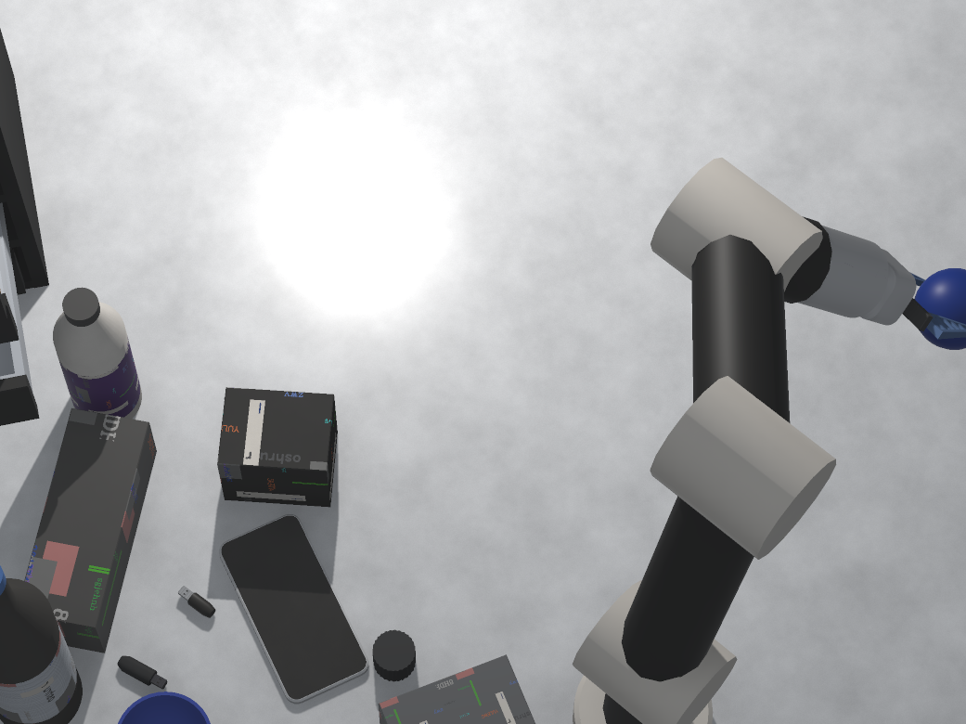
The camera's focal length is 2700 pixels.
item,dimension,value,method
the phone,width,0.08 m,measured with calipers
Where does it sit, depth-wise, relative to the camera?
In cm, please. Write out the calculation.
Physical size = 8.0 cm (from the question)
Endpoints: (253, 627), (333, 589)
Size in pixels = √((333 − 253)² + (627 − 589)²) = 89 px
Depth = focal length × physical size / size in pixels = 2700 × 8.0 / 89 = 242.7 cm
